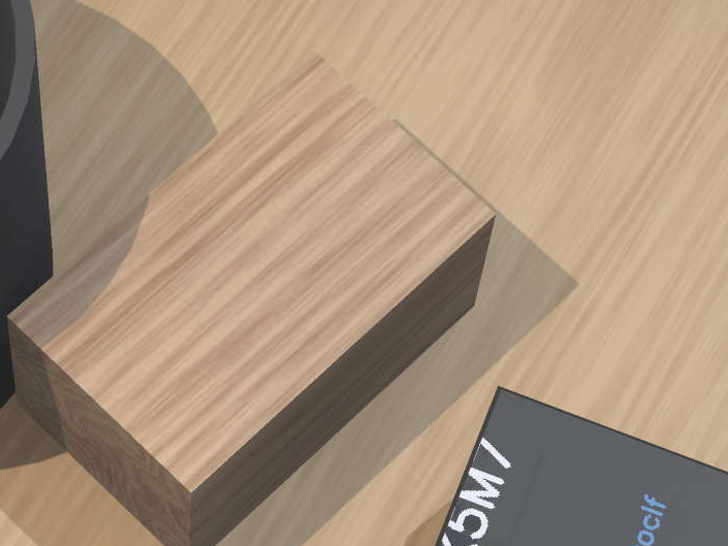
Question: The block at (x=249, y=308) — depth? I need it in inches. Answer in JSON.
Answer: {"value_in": 20.2}

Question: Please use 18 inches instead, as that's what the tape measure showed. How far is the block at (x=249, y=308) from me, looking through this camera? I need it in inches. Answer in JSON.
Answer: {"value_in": 18}

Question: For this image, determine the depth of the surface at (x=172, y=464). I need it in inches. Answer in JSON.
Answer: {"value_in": 17.6}

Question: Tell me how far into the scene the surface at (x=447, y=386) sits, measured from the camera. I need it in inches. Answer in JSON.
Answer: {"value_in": 19.4}

